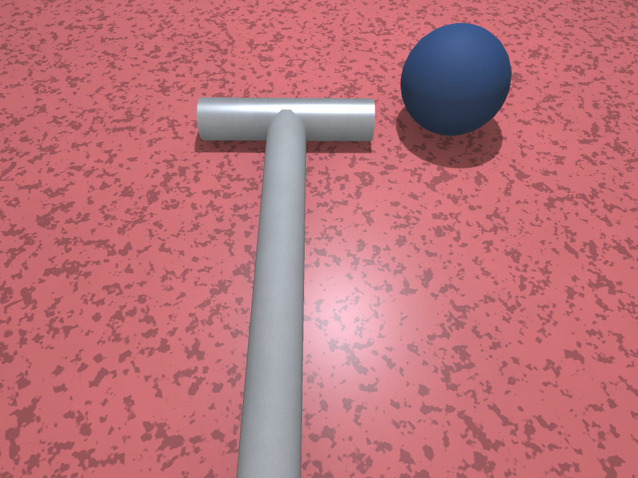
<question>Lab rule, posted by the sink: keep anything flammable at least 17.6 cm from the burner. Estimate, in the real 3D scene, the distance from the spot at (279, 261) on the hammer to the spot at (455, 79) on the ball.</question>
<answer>Around 14.5 cm.</answer>
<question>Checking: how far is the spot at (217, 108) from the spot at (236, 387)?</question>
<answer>Around 16.8 cm.</answer>
